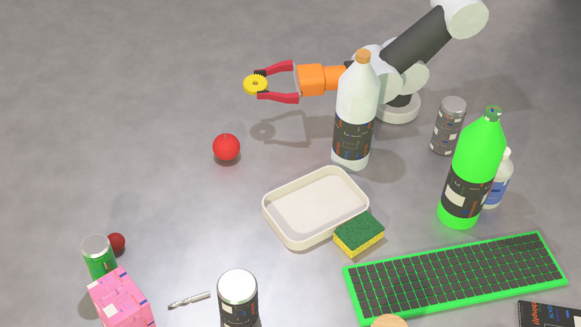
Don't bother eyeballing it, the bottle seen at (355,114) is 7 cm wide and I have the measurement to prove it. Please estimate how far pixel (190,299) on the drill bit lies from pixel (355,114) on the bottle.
41 cm

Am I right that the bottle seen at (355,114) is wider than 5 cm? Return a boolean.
true

